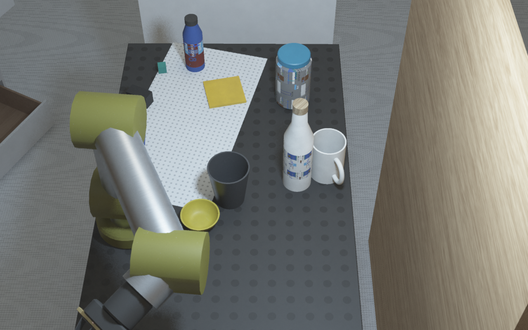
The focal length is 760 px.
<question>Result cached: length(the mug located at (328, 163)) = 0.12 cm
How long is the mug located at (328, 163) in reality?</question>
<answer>That 0.12 cm doesn't fit this picture. I'd estimate 0.12 m.</answer>
